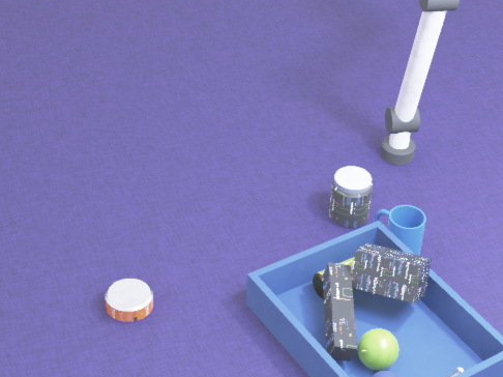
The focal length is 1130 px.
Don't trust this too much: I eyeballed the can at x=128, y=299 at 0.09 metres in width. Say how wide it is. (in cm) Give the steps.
Distance from the camera ≈ 202.5 cm
Edge pixels: (106, 300), (152, 300)
Apparent span = 152 - 106 = 46 px
Physical span = distance from the camera × apparent span / focal length = 202.5 × 46 / 1130 = 8.2 cm
